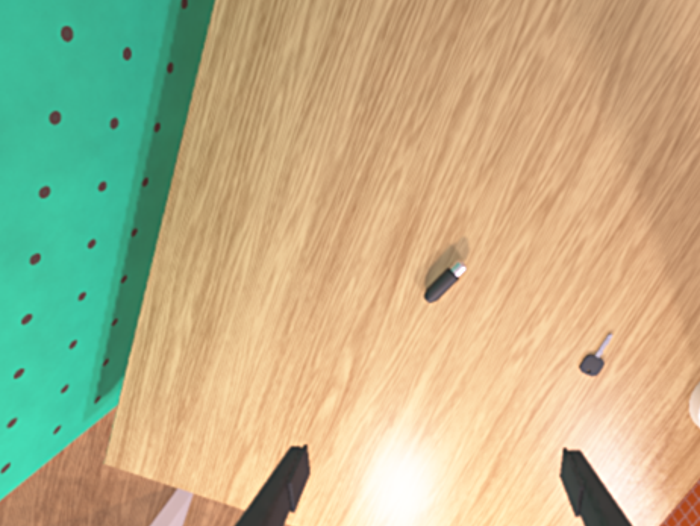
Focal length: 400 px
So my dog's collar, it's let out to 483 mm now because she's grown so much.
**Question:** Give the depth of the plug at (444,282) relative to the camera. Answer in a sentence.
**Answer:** It's roughly 375 mm from the lens.

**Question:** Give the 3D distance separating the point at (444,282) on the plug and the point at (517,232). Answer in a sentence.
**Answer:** I get 85 mm.

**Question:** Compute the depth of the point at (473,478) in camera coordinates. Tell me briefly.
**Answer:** Looks like 445 mm.

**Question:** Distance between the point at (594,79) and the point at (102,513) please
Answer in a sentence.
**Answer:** That's roughly 1995 mm.

